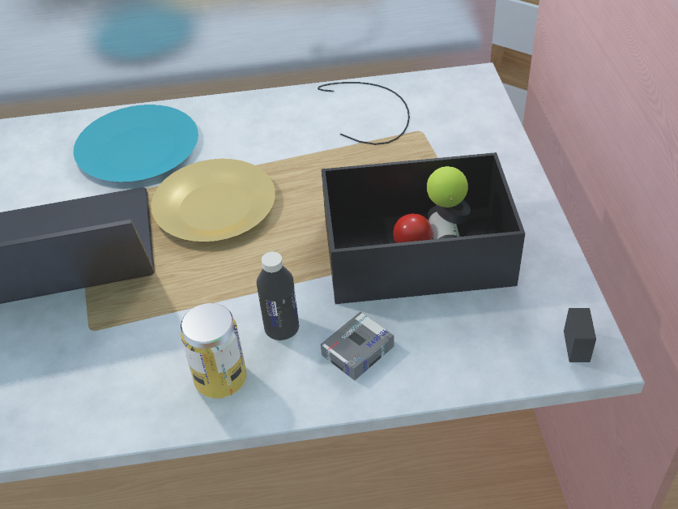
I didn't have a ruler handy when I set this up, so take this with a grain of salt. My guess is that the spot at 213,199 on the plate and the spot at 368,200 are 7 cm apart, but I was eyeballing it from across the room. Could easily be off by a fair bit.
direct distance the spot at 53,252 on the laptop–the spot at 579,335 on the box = 79 cm.
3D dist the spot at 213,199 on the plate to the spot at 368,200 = 30 cm.
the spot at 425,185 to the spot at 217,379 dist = 51 cm.
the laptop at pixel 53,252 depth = 127 cm.
